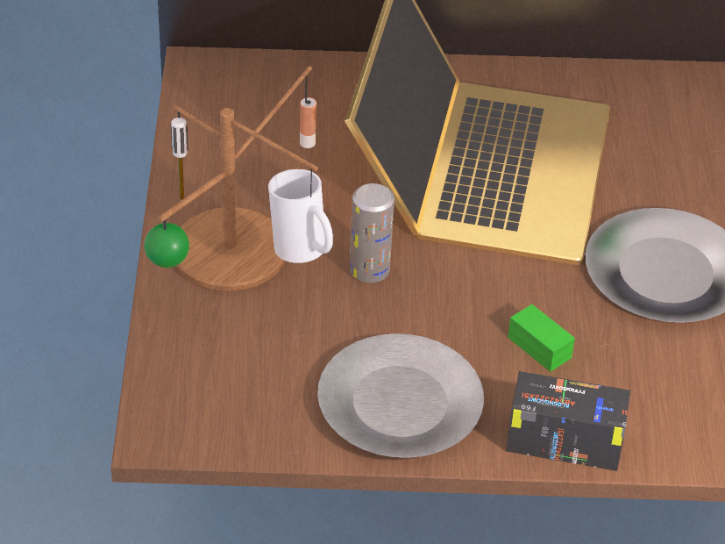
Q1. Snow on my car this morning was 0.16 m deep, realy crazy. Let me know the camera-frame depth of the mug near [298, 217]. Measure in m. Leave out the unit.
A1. 2.37

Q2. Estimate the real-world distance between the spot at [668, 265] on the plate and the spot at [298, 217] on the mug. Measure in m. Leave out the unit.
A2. 0.52

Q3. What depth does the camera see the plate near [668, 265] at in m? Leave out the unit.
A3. 2.55

